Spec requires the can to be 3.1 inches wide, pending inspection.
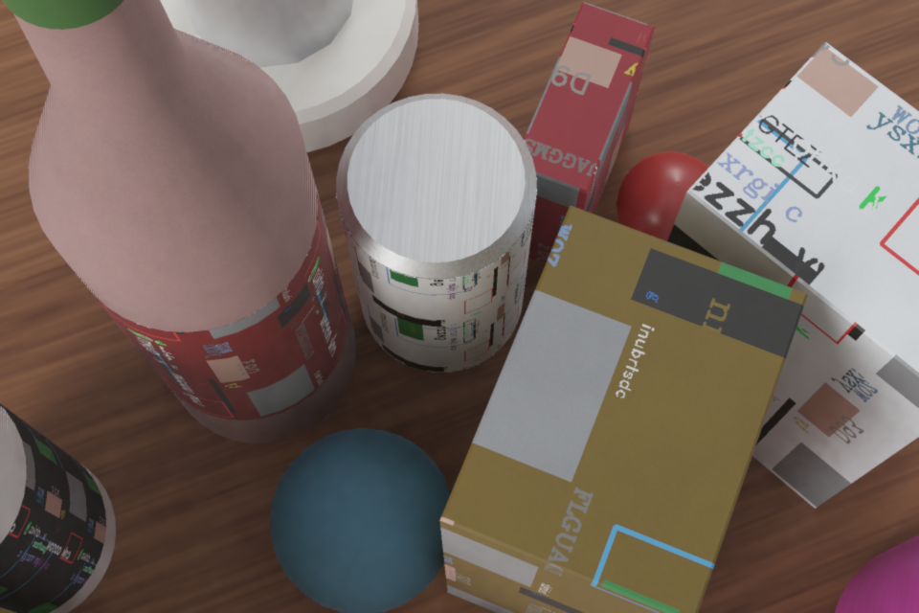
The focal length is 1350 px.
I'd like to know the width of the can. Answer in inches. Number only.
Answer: 2.4
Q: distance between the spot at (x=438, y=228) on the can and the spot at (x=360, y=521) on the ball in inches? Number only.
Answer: 4.1
